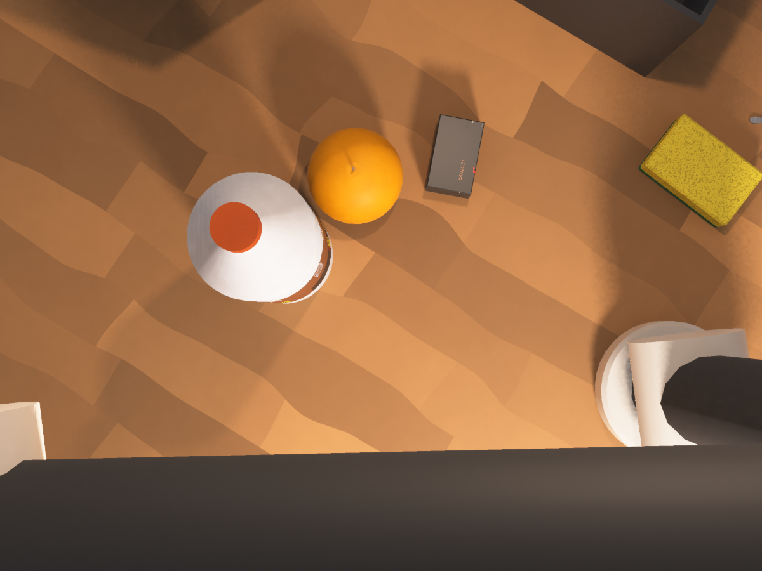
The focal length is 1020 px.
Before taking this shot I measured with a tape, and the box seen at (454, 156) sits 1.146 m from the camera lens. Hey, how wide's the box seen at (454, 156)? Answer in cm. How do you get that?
Distance: about 114.6 cm (as stated)
Opposite edges: (432, 152), (477, 160)
Size in pixels = sqrt((477 - 432)^2 + (160 - 152)^2) = 46 px
True size = distance * size in pixels / focal length = 114.6 * 46 / 1020 = 5.2 cm
